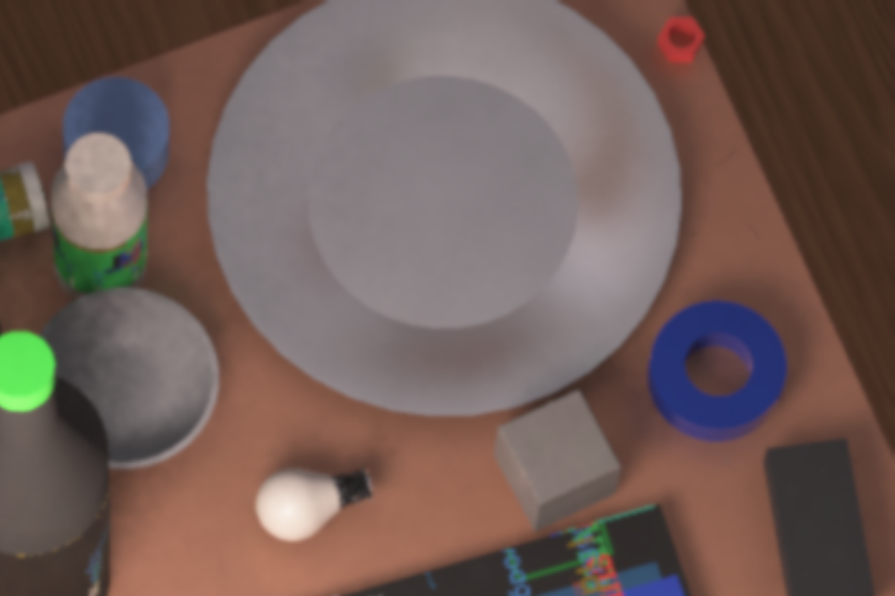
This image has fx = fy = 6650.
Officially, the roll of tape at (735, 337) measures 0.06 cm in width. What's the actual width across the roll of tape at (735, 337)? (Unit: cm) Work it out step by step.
0.06 cm can't be right, so I'll go by the picture.
Depth ≈ 316.0 cm
Endpoints: (649, 371), (785, 371)
Apparent size = 785 − 649 = 136 px
Actual size = depth × apparent size / focal length = 316.0 × 136 / 6650 = 6.5 cm
